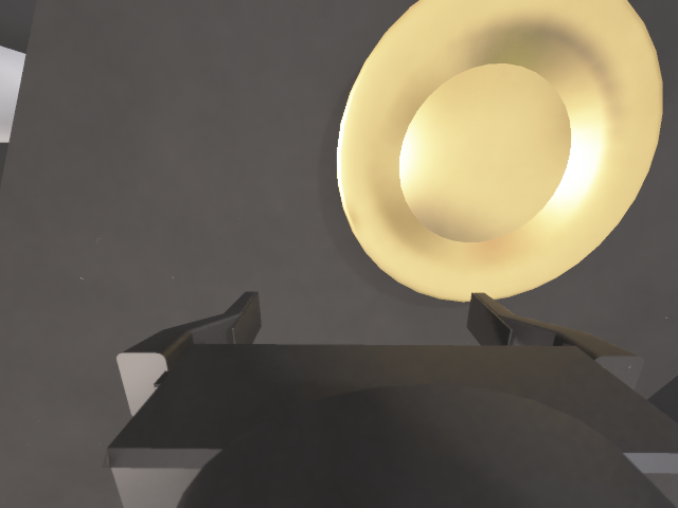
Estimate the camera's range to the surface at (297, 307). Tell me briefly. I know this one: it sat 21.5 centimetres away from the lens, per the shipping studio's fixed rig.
21.5 centimetres.
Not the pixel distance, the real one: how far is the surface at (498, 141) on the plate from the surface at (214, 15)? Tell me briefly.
It comes to 17.7 centimetres.
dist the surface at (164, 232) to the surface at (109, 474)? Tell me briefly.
I get 26.7 centimetres.
